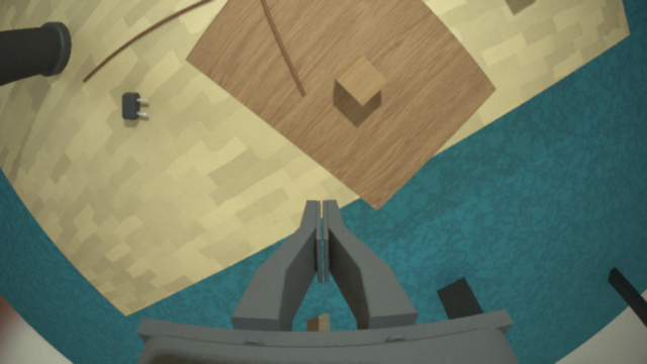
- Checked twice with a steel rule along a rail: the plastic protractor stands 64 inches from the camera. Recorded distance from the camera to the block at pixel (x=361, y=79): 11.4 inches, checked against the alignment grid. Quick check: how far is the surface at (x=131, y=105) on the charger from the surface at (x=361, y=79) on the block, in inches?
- 11 inches
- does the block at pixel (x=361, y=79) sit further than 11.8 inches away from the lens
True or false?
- False
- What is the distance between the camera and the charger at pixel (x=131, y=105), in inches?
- 12.1 inches
